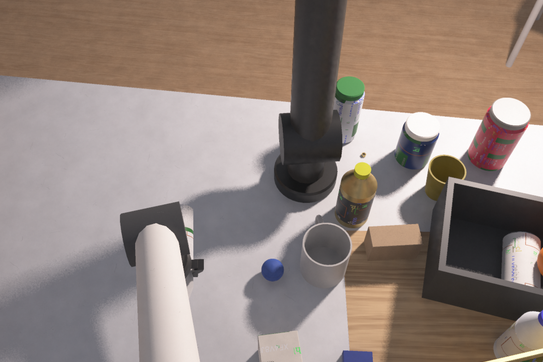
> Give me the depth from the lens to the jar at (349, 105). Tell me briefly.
Around 113.8 centimeters.
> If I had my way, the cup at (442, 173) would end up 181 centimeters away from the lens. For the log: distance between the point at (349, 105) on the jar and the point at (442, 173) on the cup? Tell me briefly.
Straight line: 24.4 centimeters.
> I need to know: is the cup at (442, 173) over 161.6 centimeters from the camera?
nope
